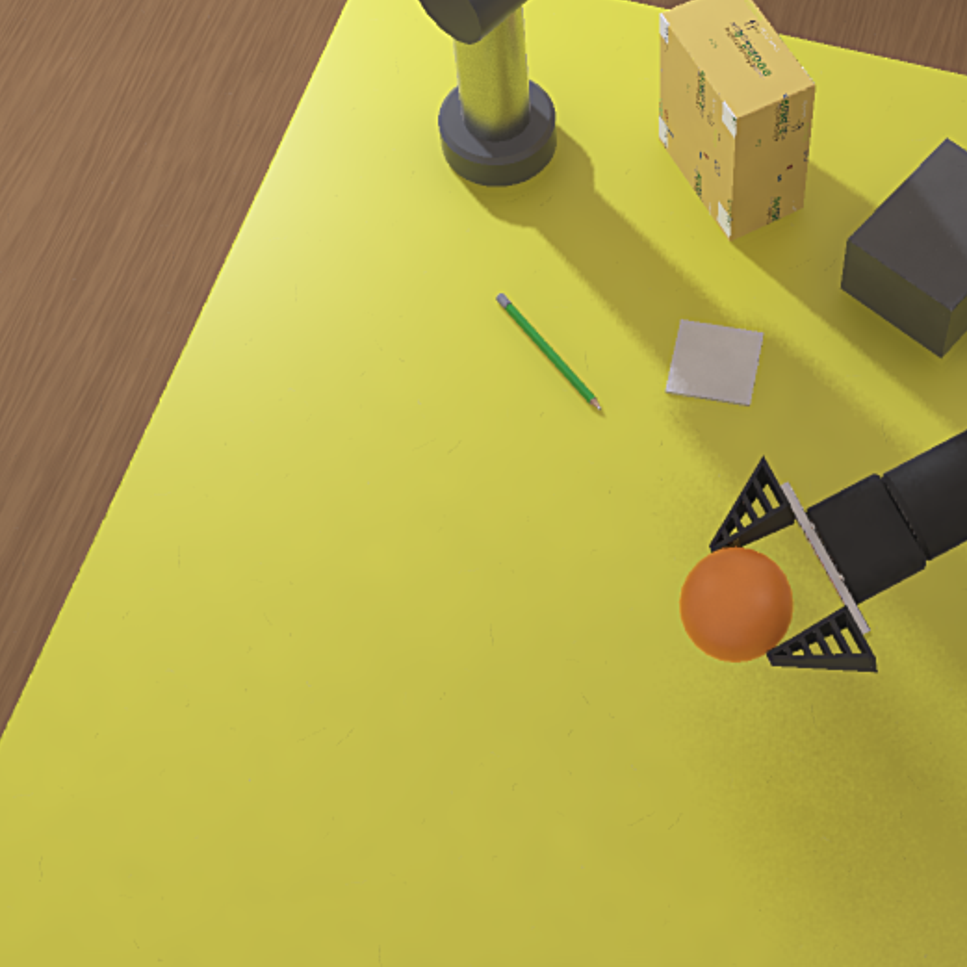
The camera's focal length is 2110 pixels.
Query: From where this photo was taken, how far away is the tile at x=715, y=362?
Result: Approximately 1.49 m.
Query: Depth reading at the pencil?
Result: Approximately 1.48 m.
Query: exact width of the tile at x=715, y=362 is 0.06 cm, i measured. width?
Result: That 0.06 cm doesn't fit this picture. I'd estimate 0.06 m.
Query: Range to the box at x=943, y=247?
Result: Approximately 1.47 m.
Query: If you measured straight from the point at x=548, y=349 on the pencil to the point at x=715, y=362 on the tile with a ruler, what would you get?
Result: Approximately 0.12 m.
